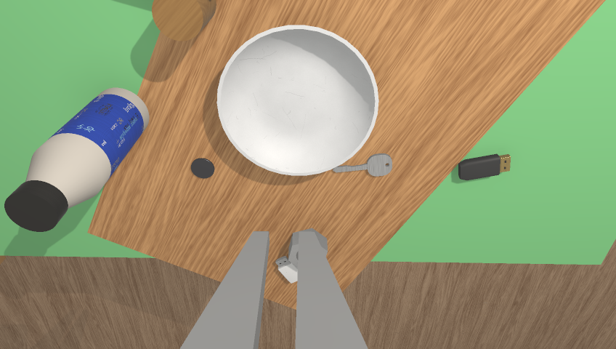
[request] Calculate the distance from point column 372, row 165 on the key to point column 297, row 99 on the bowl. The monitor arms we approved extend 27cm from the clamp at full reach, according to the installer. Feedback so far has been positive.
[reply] 9.9cm
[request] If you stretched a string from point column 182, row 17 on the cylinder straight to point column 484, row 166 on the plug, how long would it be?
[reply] 29.4cm
